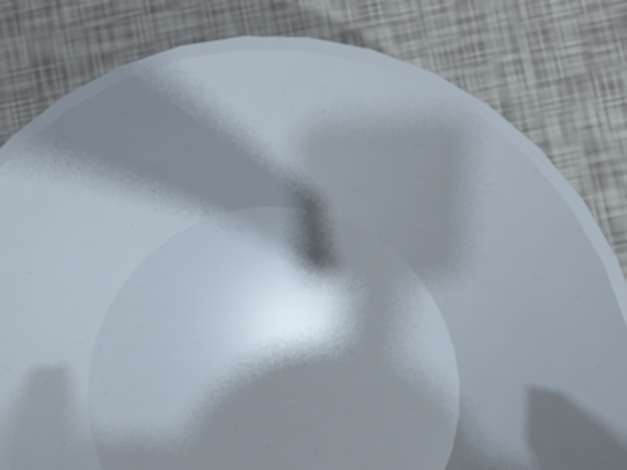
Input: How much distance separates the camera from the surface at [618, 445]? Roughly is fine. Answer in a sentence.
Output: I'd say 11 cm.
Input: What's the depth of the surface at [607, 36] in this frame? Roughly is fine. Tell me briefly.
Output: Looks like 14 cm.
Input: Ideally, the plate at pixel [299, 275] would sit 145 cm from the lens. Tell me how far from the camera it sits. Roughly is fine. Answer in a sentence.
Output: I'd estimate 13 cm.
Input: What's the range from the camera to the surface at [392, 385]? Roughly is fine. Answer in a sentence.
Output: It's about 13 cm away.
